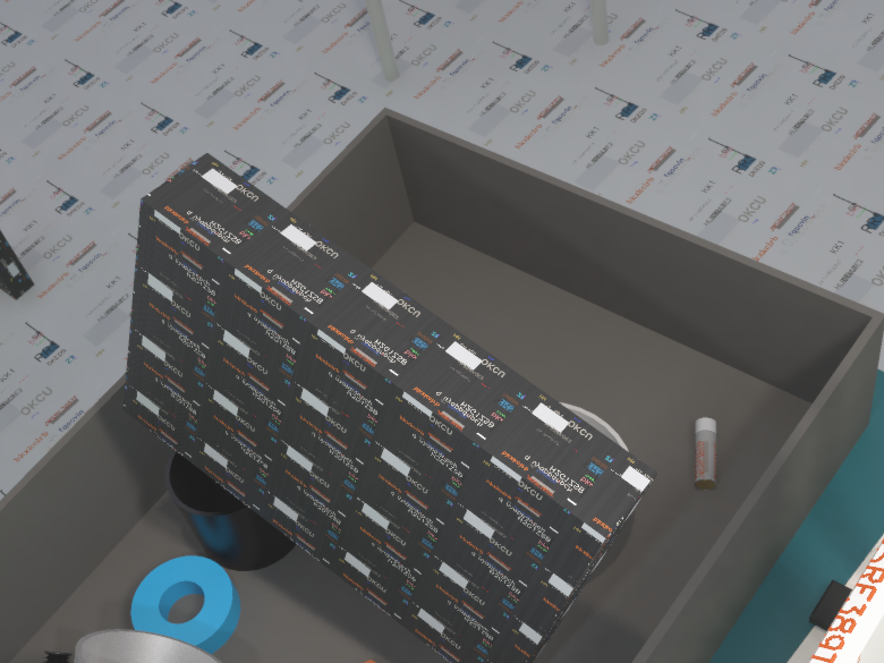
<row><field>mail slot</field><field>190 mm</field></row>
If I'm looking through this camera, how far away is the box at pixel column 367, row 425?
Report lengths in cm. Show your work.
Real size ≈ 29.6 cm
Edges: (135, 271), (582, 589)
Apparent size = √((582 - 135)² + (589 - 271)²) = 549 px
Focal length ≈ 1370 px
Depth = focal length × real size / apparent size = 1370 × 29.6 / 549 = 73.9 cm
